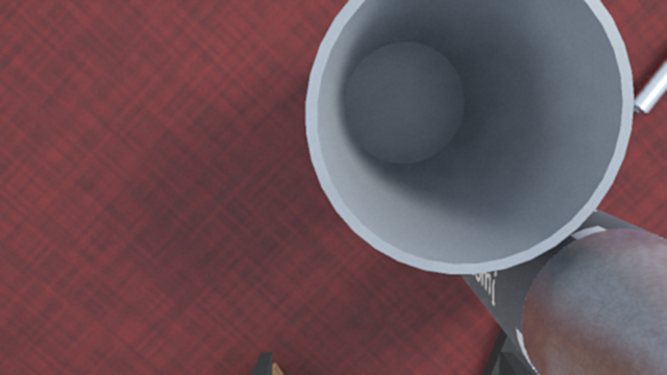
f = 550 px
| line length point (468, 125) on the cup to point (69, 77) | 184 millimeters |
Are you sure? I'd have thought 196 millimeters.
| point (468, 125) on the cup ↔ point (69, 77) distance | 184 millimeters |
